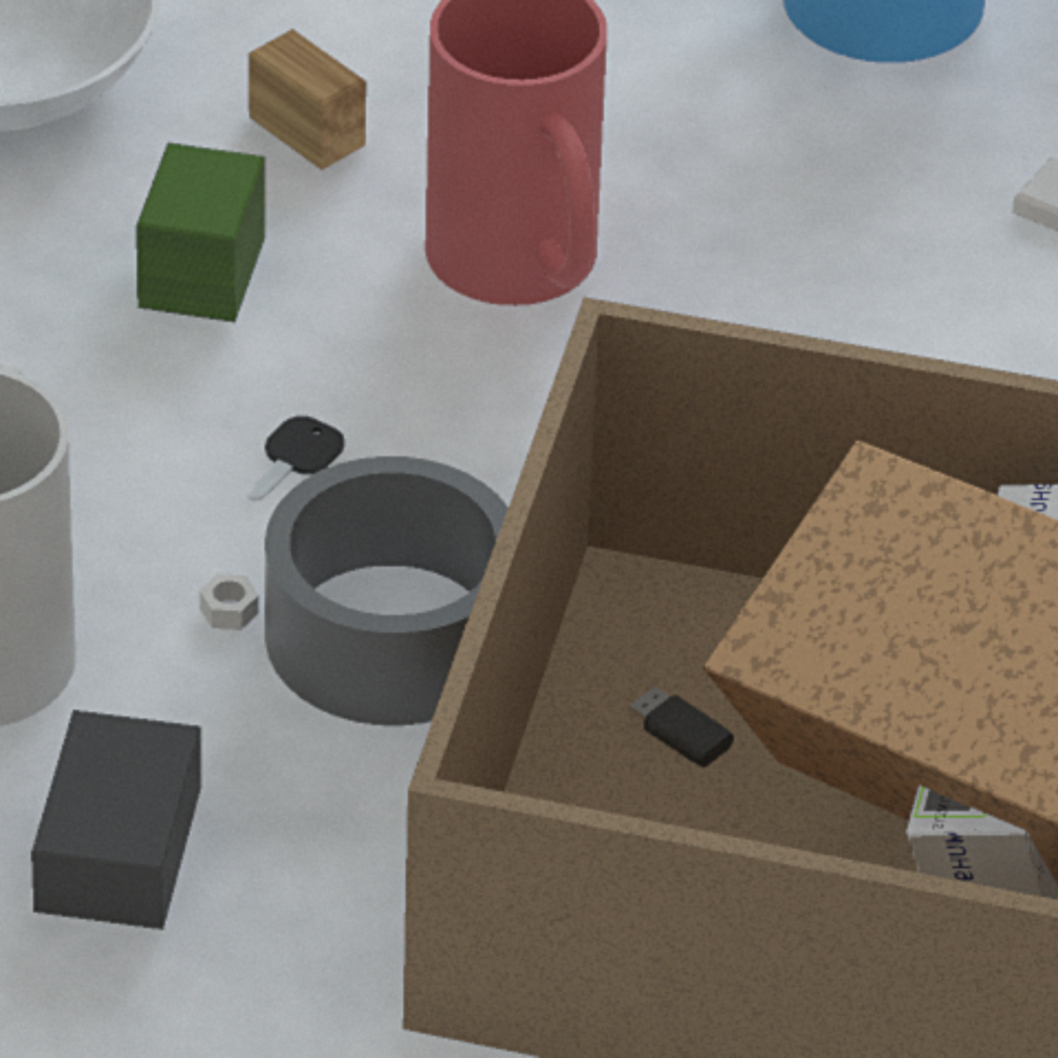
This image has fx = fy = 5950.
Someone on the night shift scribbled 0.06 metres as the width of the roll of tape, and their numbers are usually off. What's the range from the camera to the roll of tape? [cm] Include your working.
Real size ≈ 8.2 cm
Edge pixels: (265, 545), (468, 617)
Apparent size = √((468 - 265)² + (617 - 545)²) = 215 px
Depth = focal length · real size / apparent size = 5950 · 8.2 / 215 = 226.9 cm
